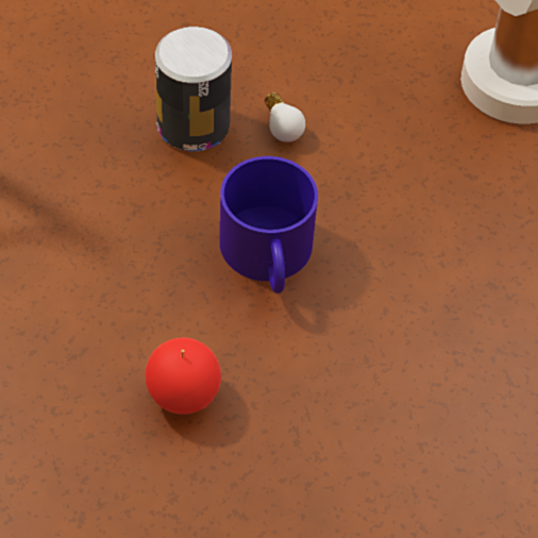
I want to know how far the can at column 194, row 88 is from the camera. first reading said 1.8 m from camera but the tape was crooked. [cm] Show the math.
Real size ≈ 12.3 cm
Opposite edges: (193, 28), (193, 150)
Apparent size = 150 − 28 = 122 px
Focal length ≈ 1440 px
Distance = focal length × real size / apparent size = 1440 × 12.3 / 122 = 145.2 cm
